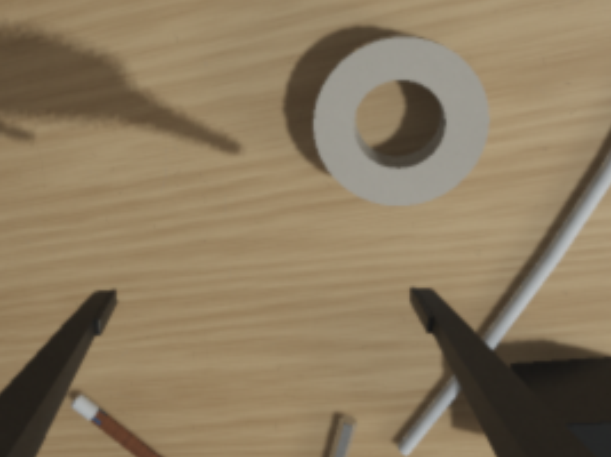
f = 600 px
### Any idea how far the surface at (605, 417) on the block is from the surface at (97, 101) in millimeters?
228

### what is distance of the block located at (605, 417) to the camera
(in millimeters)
224

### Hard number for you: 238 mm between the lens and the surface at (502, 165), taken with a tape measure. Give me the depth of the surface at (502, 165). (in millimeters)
238

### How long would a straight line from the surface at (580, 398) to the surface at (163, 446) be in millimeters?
196

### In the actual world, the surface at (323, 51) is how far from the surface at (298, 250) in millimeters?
85

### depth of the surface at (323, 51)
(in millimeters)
230

